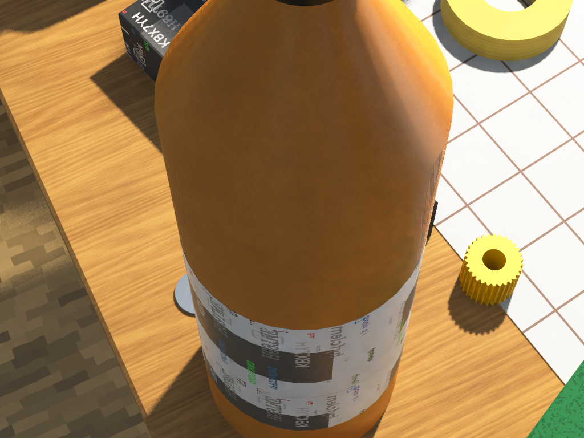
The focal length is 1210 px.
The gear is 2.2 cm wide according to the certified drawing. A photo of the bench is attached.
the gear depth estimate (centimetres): 49
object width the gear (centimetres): 2.2
